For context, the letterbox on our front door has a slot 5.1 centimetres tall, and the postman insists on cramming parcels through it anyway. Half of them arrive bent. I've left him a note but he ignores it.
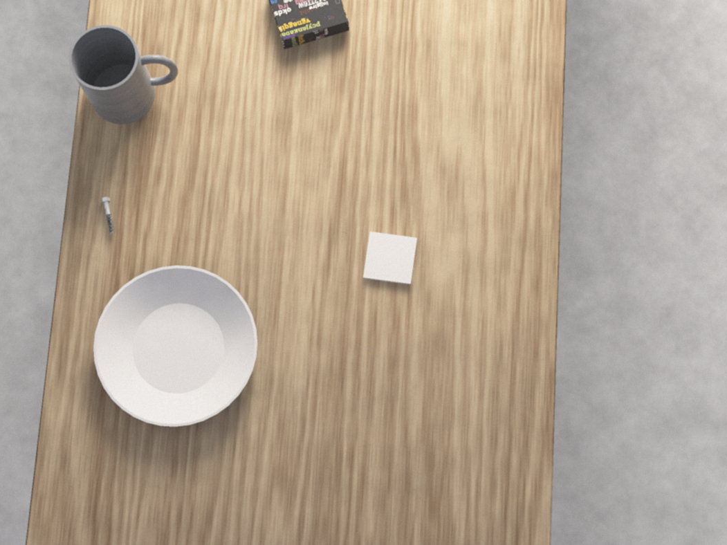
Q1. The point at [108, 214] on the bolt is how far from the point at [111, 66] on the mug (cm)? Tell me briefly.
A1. Straight line: 19 centimetres.

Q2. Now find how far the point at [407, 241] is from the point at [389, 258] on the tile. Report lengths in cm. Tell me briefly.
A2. It comes to 3 centimetres.

